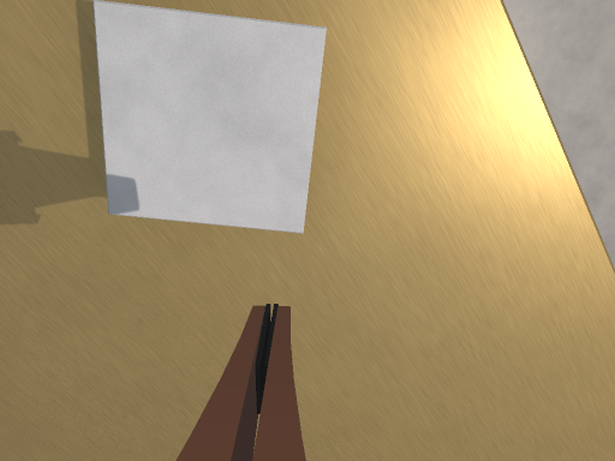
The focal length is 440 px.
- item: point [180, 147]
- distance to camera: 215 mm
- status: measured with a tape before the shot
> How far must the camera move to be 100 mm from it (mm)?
115
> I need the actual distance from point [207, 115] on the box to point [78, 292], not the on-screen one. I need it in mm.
153
